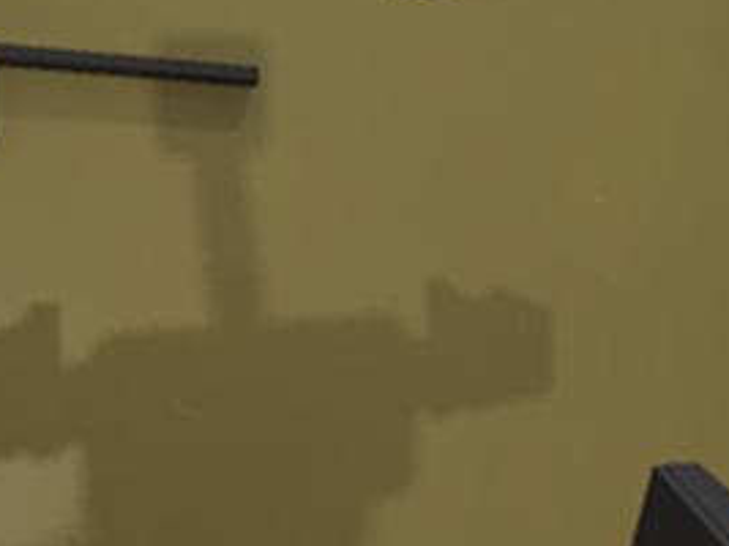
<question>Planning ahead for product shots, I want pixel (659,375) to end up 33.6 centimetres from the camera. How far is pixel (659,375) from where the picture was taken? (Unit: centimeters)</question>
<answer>The distance between the lens and pixel (659,375) is 27.4 centimetres.</answer>
